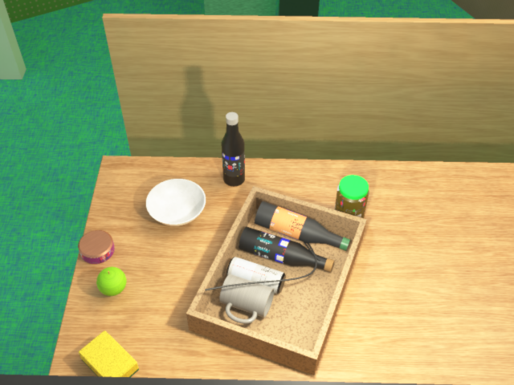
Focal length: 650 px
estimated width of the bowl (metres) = 0.15
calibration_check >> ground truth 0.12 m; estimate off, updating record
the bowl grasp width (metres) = 0.12
